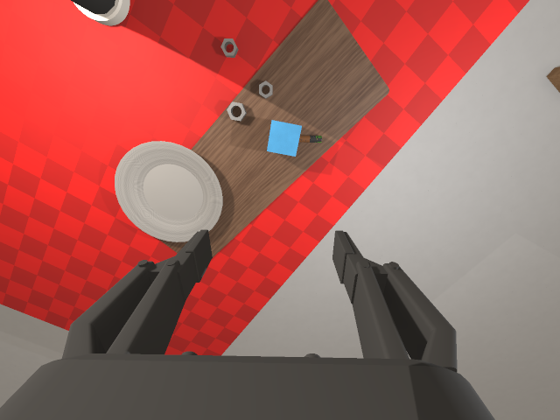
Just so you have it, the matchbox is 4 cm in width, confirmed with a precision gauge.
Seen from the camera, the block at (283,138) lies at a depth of 42 cm.
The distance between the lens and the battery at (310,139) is 46 cm.
